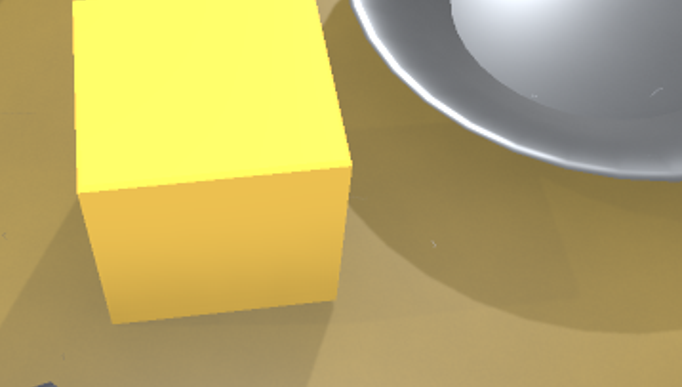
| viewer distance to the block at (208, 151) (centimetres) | 18.7 |
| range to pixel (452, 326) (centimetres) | 22.8 |
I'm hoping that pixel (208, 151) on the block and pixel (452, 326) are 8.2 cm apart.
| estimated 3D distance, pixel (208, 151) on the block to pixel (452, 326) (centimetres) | 7.6 |
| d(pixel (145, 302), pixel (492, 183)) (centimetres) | 9.5 |
